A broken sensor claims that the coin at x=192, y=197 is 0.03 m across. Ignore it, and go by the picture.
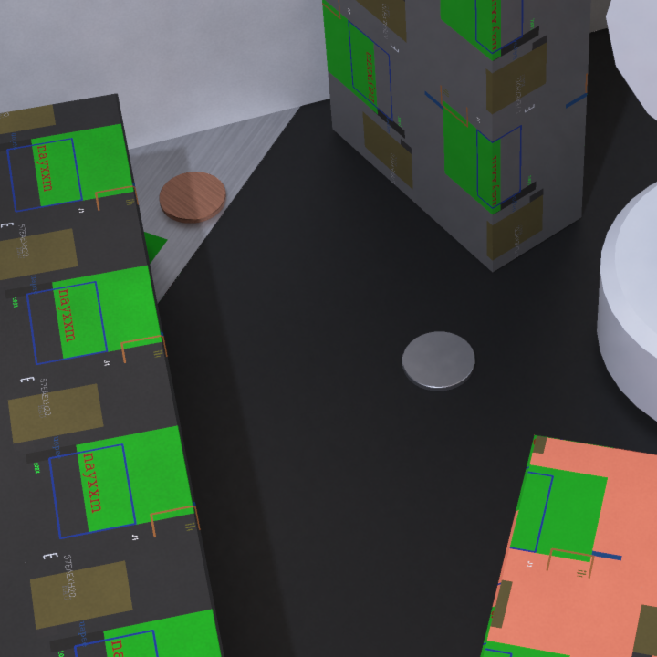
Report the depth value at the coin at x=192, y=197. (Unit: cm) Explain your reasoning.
Actual size ≈ 2.1 cm
Opposite edges: (159, 203), (225, 192)
Apparent size = √((225 − 159)² + (203 − 192)²) = 67 px
Focal length ≈ 2110 px
Depth = focal length × actual size / apparent size = 2110 × 2.1 / 67 = 66.1 cm
